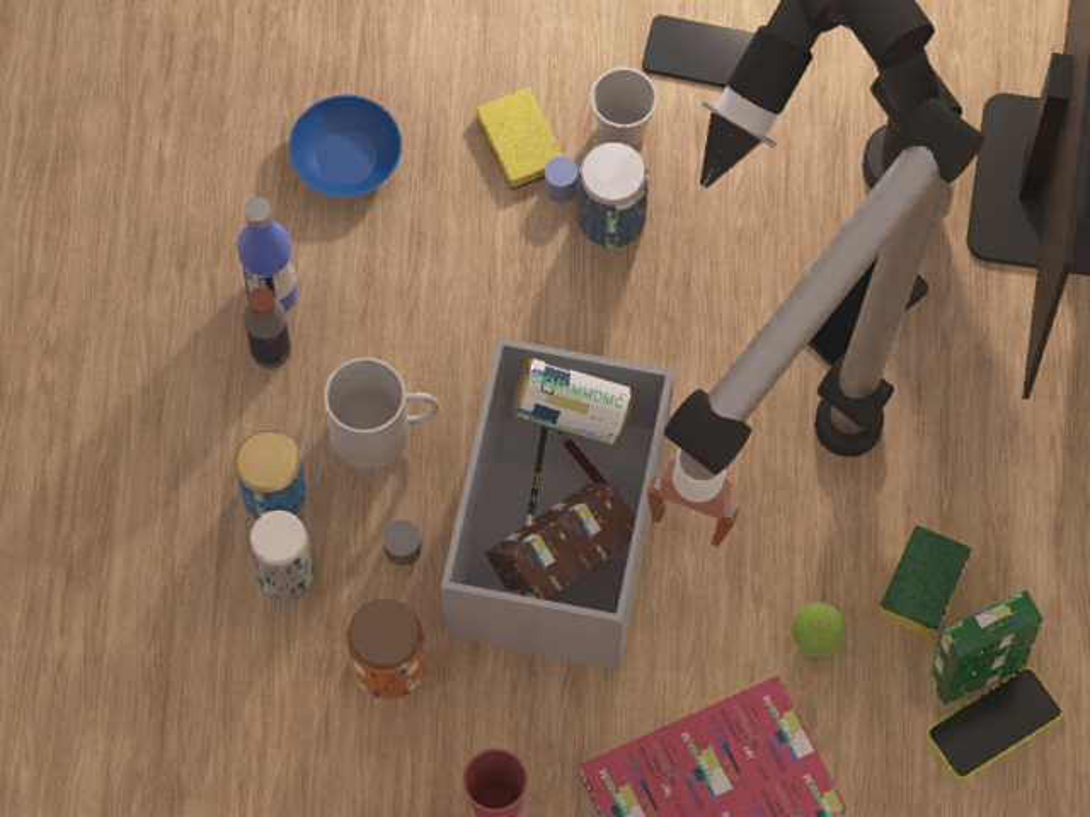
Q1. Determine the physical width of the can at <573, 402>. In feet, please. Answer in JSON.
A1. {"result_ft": 0.2}

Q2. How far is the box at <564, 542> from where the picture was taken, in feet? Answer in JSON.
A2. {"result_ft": 13.4}

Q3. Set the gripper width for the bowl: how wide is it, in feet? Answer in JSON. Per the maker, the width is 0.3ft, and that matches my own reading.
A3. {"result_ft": 0.3}

